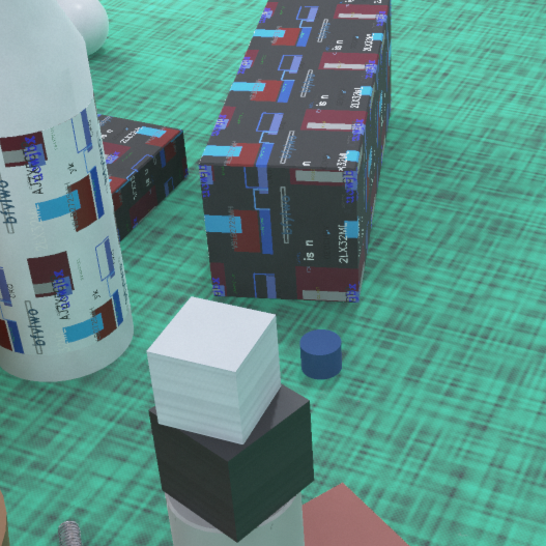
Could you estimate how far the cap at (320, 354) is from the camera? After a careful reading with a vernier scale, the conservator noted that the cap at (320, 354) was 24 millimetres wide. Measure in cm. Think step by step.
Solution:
True size = 2.4 cm (from the question)
Edges: (300, 354), (341, 354)
Apparent size = 341 - 300 = 41 px
Focal length ≈ 1140 px
Depth = focal length · true size / apparent size = 1140 · 2.4 / 41 = 66.7 cm
